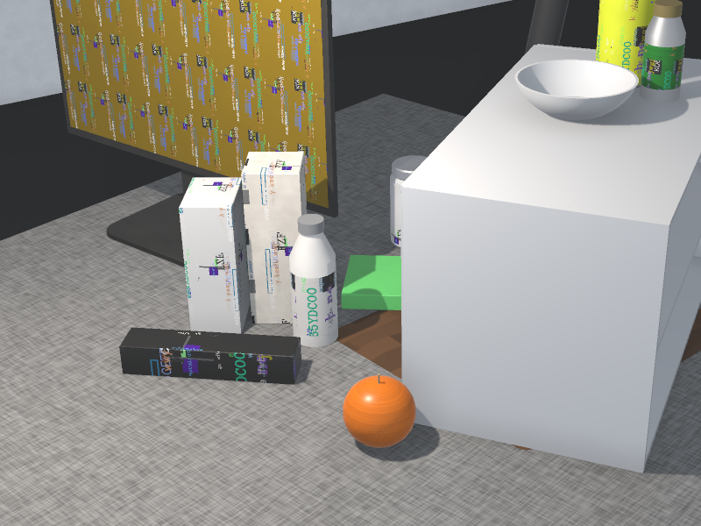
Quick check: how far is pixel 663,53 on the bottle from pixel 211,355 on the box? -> 59.9 centimetres
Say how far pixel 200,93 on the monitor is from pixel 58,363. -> 40.8 centimetres
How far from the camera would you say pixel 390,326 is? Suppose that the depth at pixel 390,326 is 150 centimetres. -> 150 centimetres
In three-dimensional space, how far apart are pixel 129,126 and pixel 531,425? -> 79.9 centimetres
